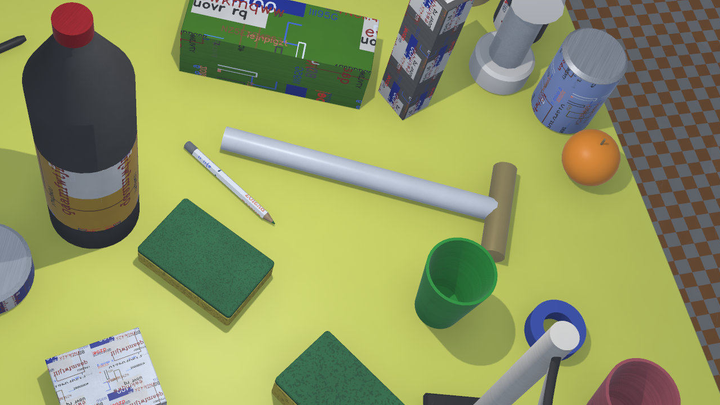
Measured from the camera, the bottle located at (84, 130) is 788 mm away.
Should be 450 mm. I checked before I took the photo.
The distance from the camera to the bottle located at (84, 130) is 450 mm.
